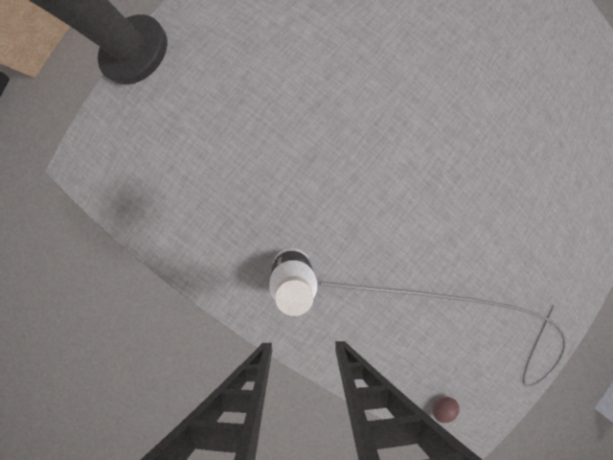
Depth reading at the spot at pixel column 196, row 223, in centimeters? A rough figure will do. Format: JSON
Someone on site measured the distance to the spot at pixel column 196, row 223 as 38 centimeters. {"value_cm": 38}
